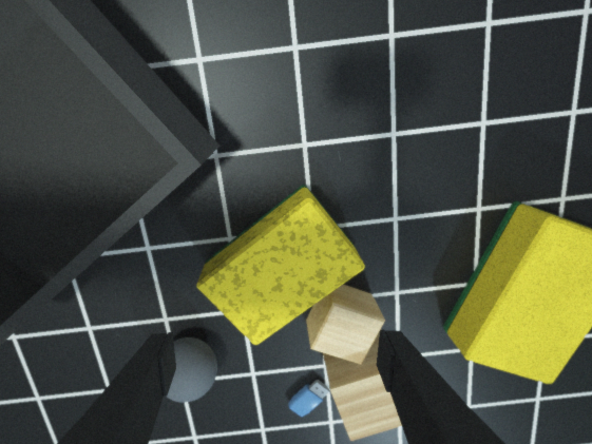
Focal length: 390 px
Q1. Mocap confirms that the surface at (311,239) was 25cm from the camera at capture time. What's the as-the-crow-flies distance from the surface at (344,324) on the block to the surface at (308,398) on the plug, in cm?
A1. 9.9

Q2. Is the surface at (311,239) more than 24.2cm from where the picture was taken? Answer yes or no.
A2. yes

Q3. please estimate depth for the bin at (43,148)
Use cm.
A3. 25.7

